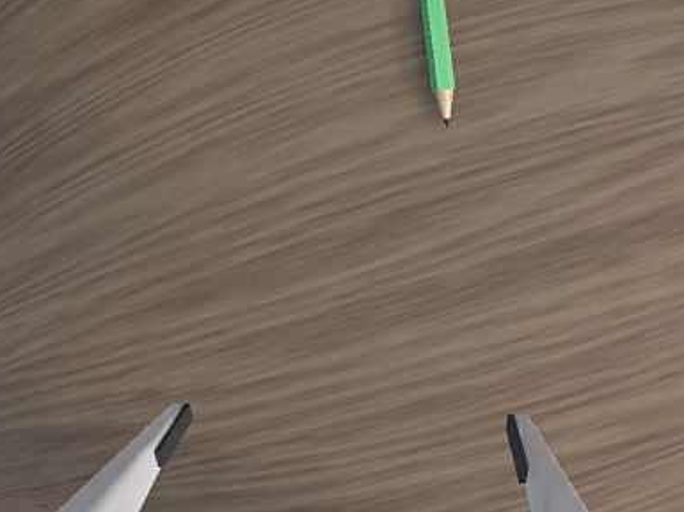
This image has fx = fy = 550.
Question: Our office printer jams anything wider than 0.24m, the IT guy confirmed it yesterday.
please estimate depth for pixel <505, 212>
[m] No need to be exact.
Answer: Somewhere near 0.24m.

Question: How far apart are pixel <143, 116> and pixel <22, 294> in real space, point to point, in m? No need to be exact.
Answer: Around 0.13m, point to point.

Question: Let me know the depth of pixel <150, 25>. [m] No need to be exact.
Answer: I'd estimate 0.24m.

